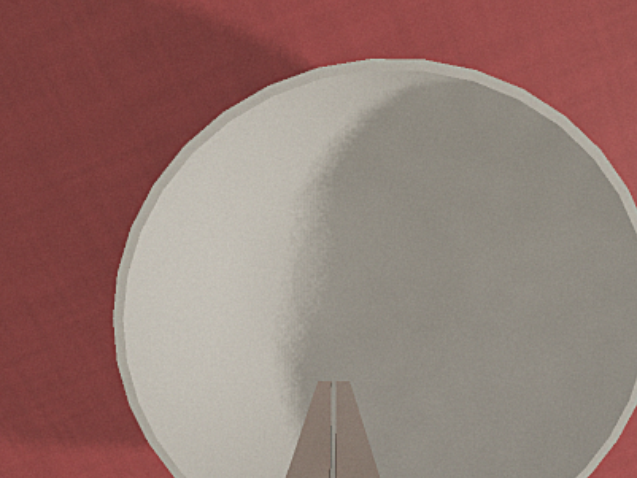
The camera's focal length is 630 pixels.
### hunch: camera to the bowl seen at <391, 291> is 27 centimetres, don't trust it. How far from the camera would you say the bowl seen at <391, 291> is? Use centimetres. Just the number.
24.7

